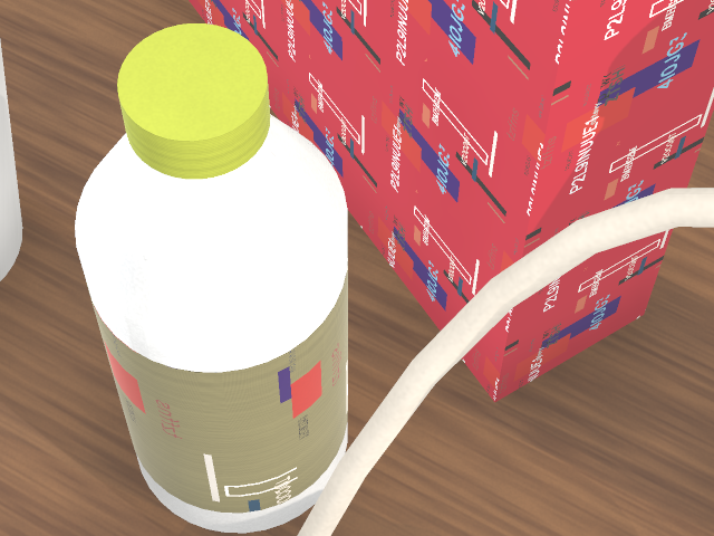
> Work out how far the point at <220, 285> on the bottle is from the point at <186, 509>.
From the point at <220, 285> on the bottle to the point at <186, 509> it is 0.117 meters.
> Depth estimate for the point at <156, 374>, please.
Measured from the camera, the point at <156, 374> is 0.345 meters away.
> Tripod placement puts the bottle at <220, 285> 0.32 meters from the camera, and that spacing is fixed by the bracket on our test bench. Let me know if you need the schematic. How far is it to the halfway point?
That would be 0.16 meters.
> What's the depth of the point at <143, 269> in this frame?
The point at <143, 269> sits 0.321 meters from the camera.
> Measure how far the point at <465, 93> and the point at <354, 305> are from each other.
As the crow flies, the point at <465, 93> to the point at <354, 305> is 0.121 meters.
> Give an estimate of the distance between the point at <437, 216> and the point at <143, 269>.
The segment joining the point at <437, 216> and the point at <143, 269> has a length of 0.115 meters.
